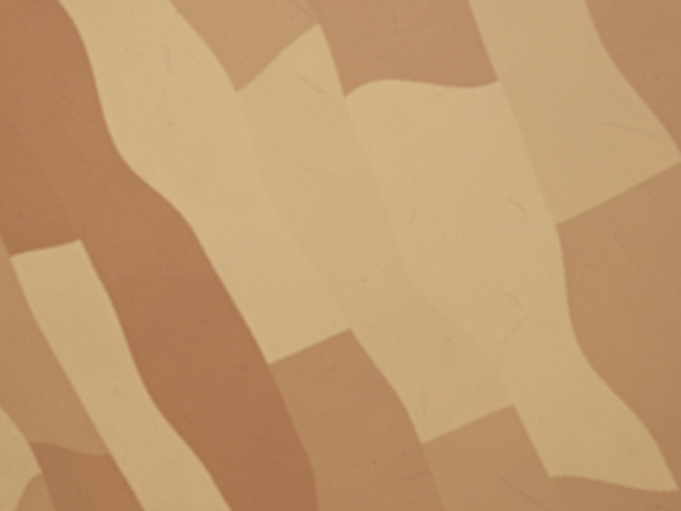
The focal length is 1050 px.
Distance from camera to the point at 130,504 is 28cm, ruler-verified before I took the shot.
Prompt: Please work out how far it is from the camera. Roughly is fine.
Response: 28cm

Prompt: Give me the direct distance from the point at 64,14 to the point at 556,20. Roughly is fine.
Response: approximately 12cm

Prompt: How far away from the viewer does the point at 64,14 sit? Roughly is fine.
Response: approximately 25cm

